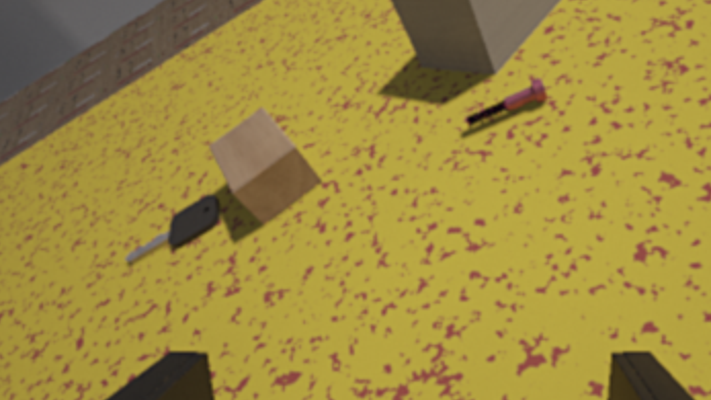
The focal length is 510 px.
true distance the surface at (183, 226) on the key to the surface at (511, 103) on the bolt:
17.1 centimeters
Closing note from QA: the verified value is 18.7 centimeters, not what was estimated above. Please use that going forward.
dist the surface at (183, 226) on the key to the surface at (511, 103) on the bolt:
18.7 centimeters
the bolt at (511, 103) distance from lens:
22.4 centimeters
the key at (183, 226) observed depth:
29.9 centimeters
